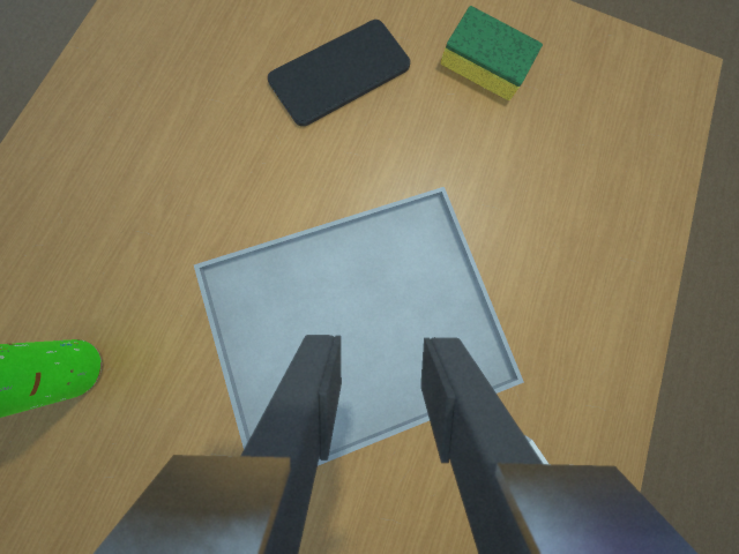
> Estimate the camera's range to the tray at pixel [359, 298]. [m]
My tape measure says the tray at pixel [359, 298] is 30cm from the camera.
0.3
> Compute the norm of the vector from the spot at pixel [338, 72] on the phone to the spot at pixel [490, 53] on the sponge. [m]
0.174
